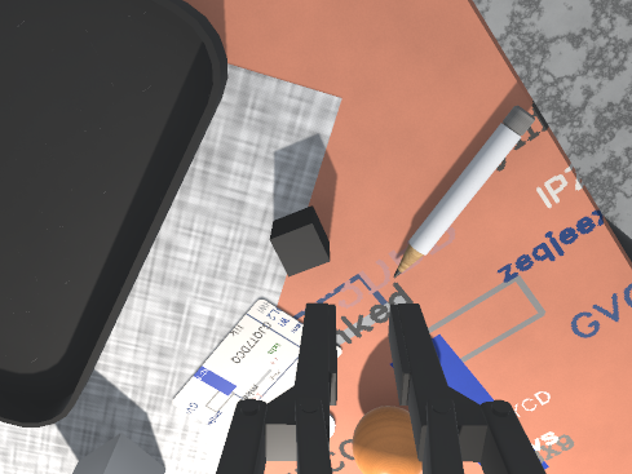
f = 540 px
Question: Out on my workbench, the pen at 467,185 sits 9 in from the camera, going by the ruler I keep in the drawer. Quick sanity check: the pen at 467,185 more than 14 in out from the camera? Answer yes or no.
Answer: no

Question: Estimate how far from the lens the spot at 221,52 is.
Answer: It's 8 in away.

